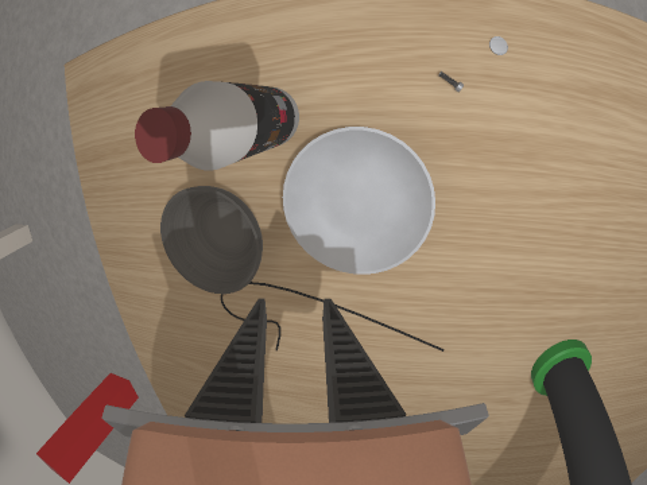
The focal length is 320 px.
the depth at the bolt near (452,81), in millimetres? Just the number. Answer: 246
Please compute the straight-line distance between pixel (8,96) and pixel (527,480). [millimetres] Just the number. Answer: 3137
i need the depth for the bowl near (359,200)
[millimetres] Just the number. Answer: 311
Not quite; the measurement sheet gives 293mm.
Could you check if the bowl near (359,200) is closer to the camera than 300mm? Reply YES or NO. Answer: YES
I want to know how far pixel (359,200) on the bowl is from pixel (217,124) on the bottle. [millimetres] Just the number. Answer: 161
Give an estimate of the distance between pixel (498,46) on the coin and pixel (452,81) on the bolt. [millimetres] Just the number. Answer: 57
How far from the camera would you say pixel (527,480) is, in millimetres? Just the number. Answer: 432
